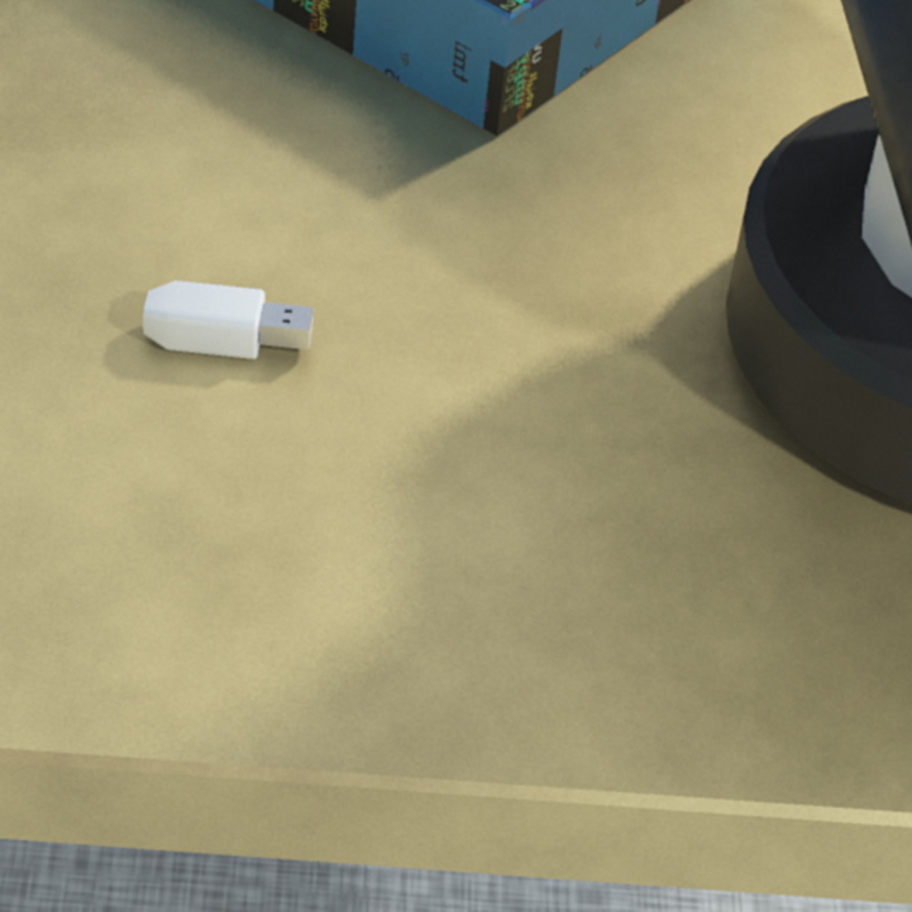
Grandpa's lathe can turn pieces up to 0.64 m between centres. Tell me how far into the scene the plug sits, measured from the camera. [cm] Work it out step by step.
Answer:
Real span ~ 3.9 cm
Opposite edges: (144, 312), (310, 330)
Span in pixels = sqrt((310 - 144)**2 + (330 - 312)**2) = 167 px
Focal length ~ 2580 px
Distance from the camera = focal length * real span / span in pixels = 2580 * 3.9 / 167 = 60.3 cm
